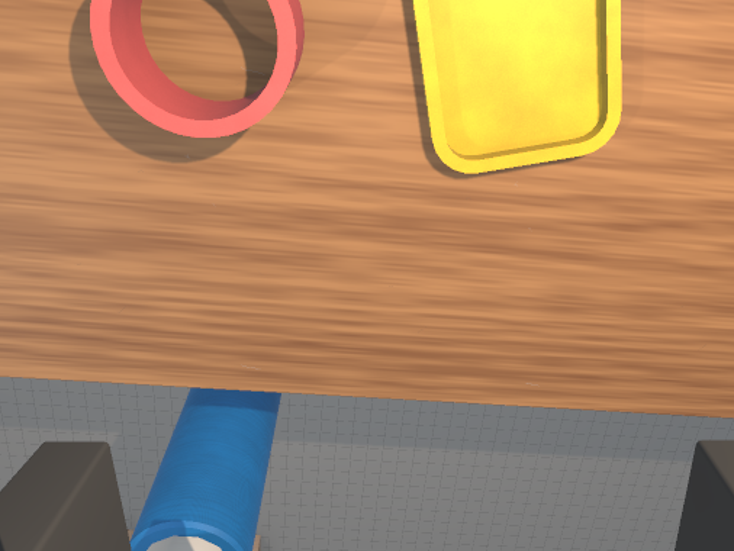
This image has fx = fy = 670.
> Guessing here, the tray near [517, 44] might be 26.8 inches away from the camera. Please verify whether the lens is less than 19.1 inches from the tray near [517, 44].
yes
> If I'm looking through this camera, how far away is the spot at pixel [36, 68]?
14.4 inches from the camera.
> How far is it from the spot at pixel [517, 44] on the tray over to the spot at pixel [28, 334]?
Roughly 13.6 inches in a straight line.
